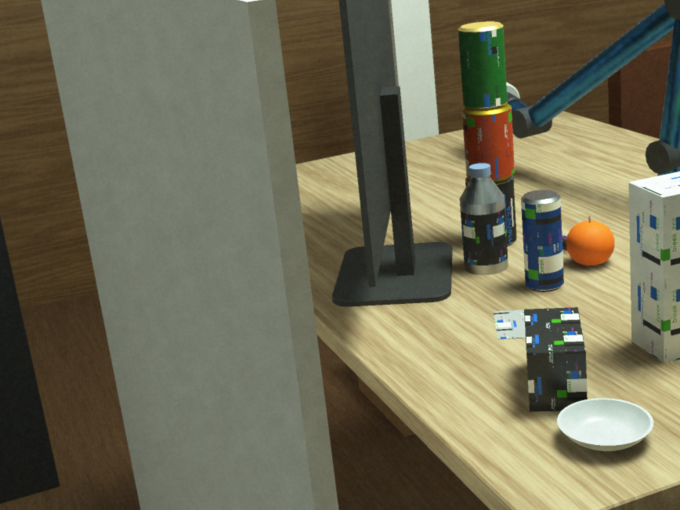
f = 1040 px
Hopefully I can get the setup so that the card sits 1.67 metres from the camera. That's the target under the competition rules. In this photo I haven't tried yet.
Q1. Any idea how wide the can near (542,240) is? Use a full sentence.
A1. Width-wise, the can near (542,240) comes in at 0.05 metres.

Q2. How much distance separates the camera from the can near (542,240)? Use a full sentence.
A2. The can near (542,240) is at a depth of 1.42 metres.

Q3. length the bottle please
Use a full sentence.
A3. The span of the bottle along its longest direction is 0.16 metres.

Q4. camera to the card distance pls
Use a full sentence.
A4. The depth at the card is 1.35 metres.

